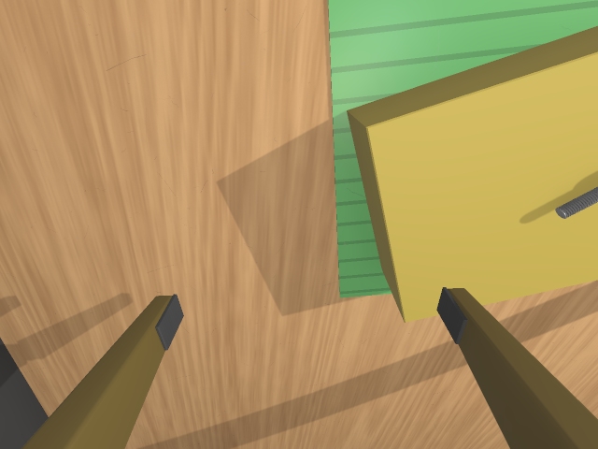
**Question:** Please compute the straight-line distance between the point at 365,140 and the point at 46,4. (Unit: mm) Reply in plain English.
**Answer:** Around 225mm.

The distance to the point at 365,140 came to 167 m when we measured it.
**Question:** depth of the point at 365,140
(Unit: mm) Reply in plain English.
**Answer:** About 167mm, going by the photo. Is 167 m a typo?

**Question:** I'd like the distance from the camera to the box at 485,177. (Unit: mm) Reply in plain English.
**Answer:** It's about 168mm away.

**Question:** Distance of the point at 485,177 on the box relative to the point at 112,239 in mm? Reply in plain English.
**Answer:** Roughly 311mm in a straight line.

